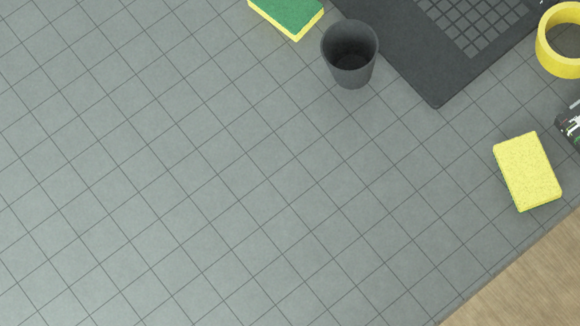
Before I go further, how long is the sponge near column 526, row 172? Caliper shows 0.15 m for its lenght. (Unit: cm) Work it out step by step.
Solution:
Real size ≈ 15.0 cm (from the question)
So the length is 15.0 cm.
